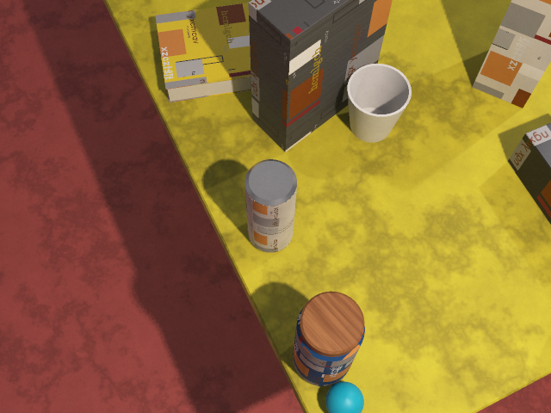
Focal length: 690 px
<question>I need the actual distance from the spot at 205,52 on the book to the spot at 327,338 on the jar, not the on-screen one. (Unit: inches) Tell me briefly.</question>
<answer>approx 17.3 in</answer>
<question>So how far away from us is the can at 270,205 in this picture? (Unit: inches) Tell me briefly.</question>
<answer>Roughly 27.1 in.</answer>
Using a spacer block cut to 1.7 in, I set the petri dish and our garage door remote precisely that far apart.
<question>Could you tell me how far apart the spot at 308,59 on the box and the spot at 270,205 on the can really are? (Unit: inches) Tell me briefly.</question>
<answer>Roughly 6.4 in in a straight line.</answer>
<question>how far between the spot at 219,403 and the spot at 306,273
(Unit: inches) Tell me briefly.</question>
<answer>It comes to 29.4 in.</answer>
